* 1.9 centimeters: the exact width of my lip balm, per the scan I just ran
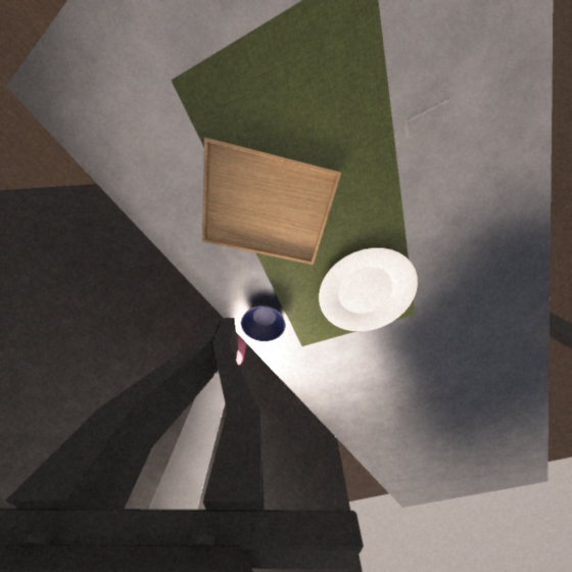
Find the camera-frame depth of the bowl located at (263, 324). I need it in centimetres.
48.3

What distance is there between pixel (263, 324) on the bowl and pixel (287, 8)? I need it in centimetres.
49

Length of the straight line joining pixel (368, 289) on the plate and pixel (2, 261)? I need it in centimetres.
74.5

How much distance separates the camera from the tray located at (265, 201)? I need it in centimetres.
35.4

